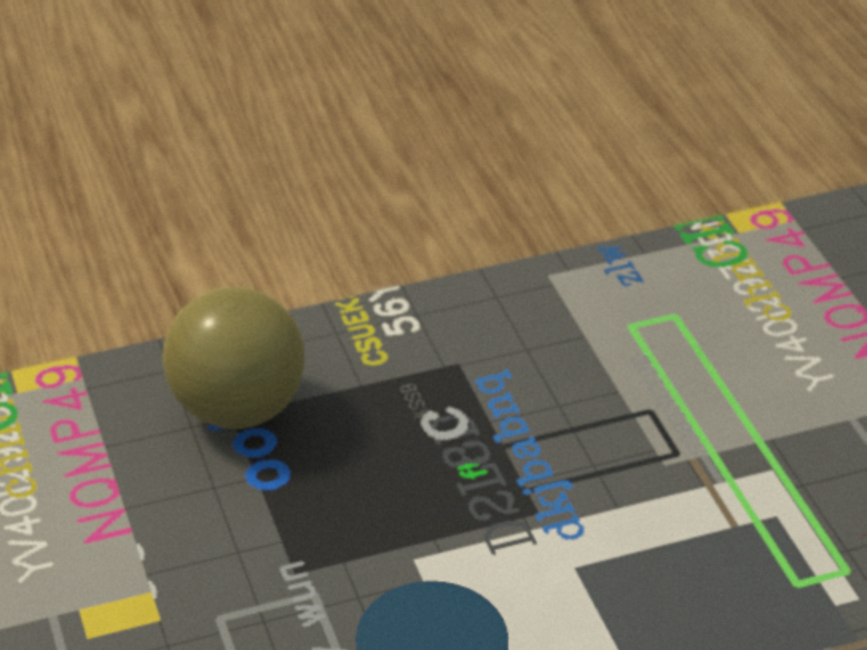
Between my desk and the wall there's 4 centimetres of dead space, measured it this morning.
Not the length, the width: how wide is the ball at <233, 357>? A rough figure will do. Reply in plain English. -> Measured across, the ball at <233, 357> comes to 4 centimetres.
